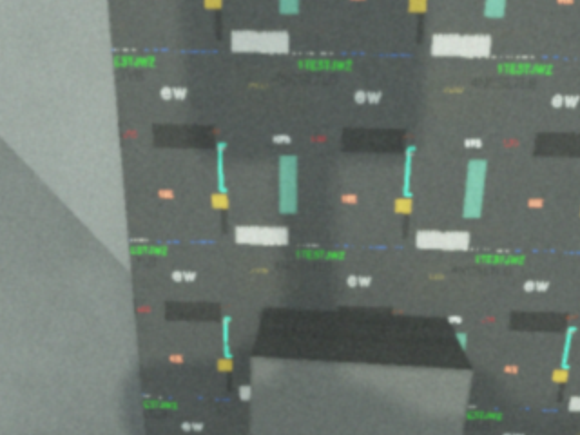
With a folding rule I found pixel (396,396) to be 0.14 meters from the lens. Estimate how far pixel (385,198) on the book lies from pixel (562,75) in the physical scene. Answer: 0.053 meters
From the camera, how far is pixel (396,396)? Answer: 0.14 meters
